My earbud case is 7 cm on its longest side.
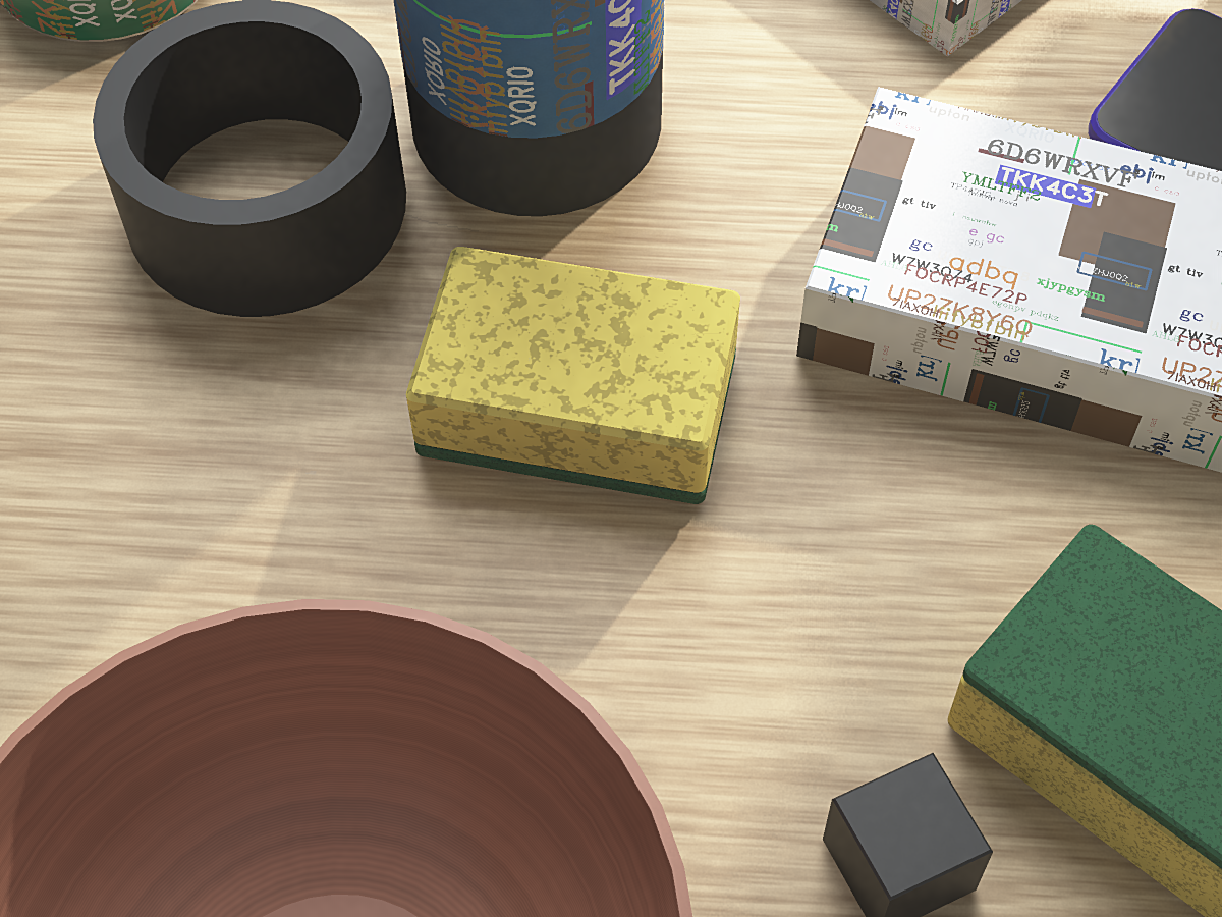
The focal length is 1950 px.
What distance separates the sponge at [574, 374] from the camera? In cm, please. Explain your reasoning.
True span ≈ 9.4 cm
Edges: (420, 346), (725, 399)
Span in the image = √((725 - 420)² + (399 - 346)²) = 310 px
Distance from the camera = focal length · true span / span in the image = 1950 · 9.4 / 310 = 59.1 cm
